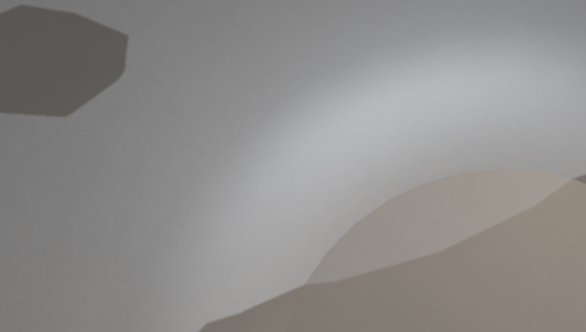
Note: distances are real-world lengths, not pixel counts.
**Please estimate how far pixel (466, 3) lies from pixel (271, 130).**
About 30 mm apart.

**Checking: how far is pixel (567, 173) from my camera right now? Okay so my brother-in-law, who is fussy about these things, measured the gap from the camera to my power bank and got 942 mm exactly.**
142 mm or so.

